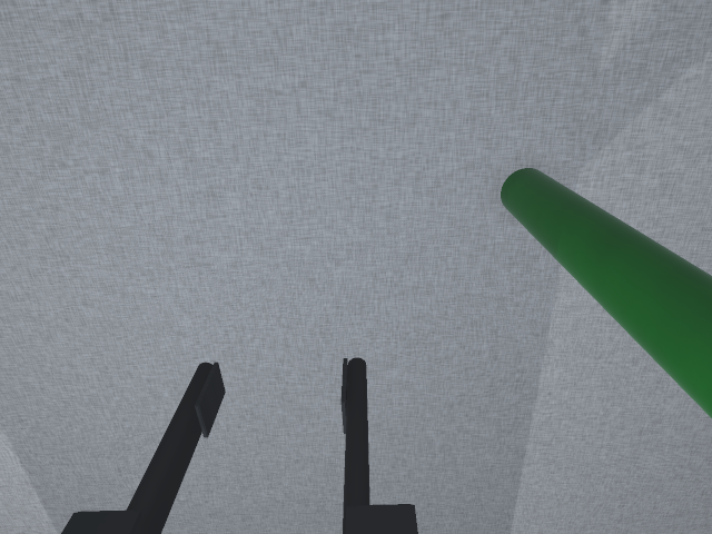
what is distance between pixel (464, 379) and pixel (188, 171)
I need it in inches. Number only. 29.6
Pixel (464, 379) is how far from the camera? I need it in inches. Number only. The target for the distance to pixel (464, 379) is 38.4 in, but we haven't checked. 39.5
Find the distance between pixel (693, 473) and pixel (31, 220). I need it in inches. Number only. 66.3
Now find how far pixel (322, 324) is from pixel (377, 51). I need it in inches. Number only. 21.7
